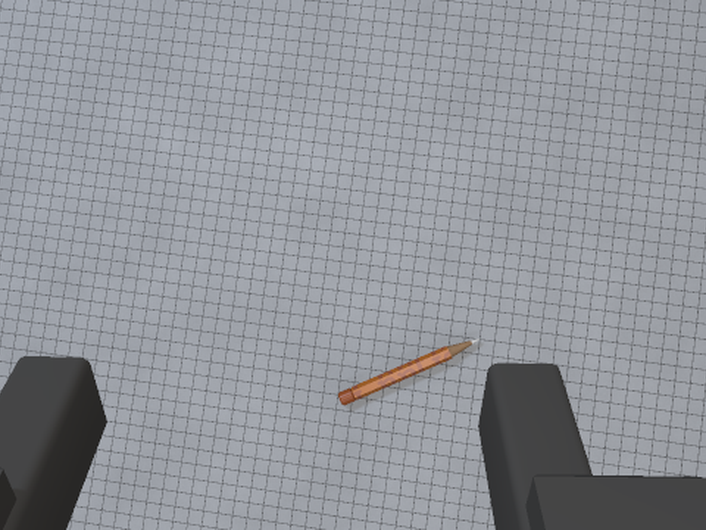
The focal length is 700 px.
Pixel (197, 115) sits 431 mm from the camera.
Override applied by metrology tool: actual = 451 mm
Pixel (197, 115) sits 451 mm from the camera.
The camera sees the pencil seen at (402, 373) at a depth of 424 mm.
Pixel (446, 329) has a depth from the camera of 432 mm.
